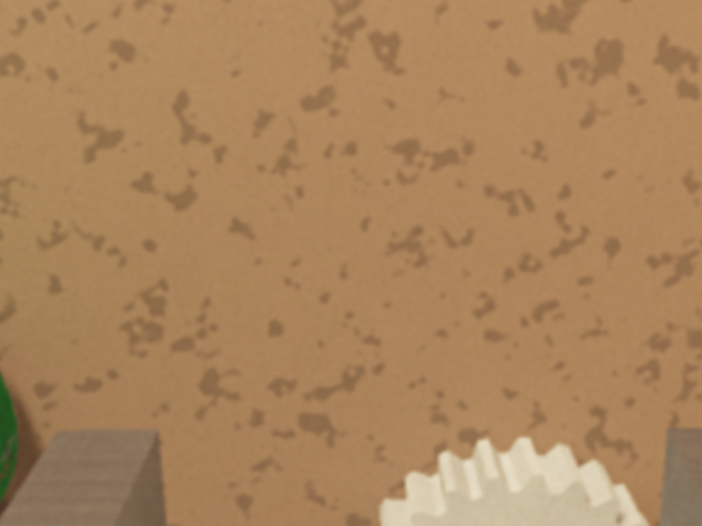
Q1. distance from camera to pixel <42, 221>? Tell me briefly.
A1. In camera coordinates, pixel <42, 221> has a depth of 19.5 cm.

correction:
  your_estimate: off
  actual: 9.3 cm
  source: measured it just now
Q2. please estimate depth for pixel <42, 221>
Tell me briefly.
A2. Relative to the camera, pixel <42, 221> sits at a depth of 9.3 cm.

